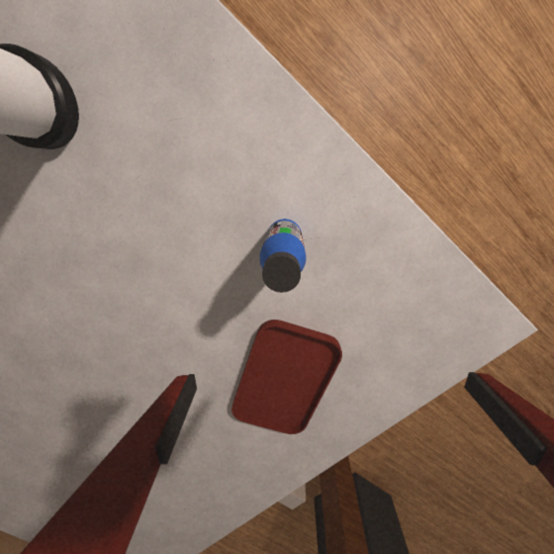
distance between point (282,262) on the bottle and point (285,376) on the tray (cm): 26.4
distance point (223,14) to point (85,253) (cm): 31.4
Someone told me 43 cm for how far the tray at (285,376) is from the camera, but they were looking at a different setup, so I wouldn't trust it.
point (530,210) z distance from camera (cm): 116.4
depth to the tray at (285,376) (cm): 40.1
